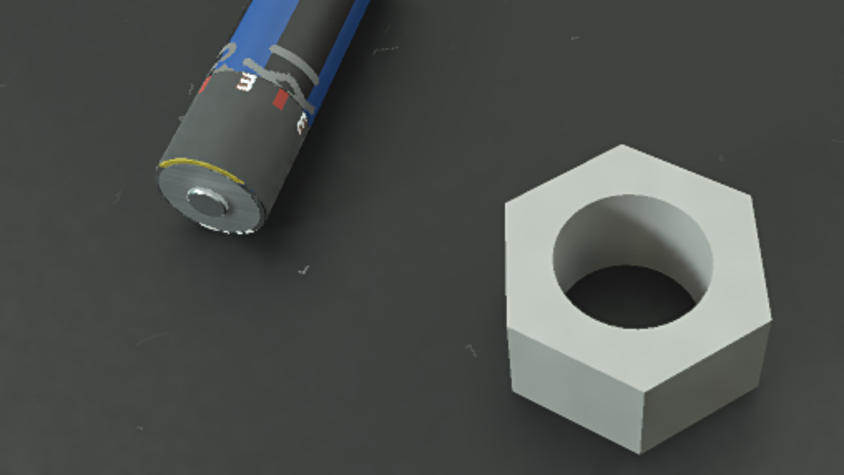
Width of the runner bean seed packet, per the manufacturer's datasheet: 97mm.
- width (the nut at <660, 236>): 38mm.
